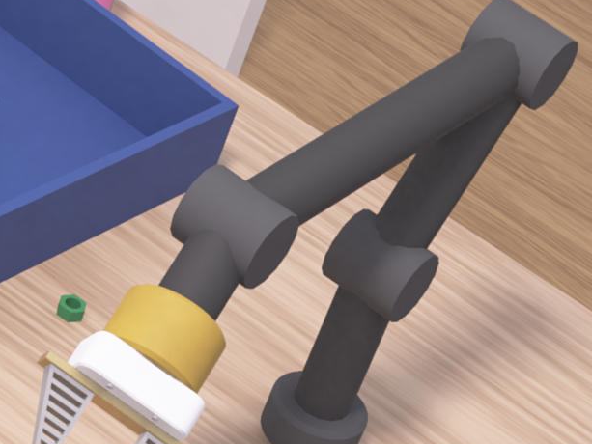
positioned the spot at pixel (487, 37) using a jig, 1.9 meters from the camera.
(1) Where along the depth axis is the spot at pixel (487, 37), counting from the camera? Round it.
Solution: 1.9 meters
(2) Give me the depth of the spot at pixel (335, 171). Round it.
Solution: Approximately 1.8 meters
